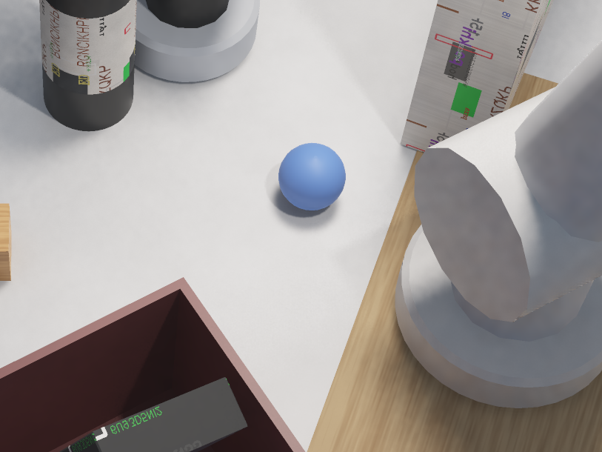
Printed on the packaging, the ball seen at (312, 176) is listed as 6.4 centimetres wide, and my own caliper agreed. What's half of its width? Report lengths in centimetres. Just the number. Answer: 3.2
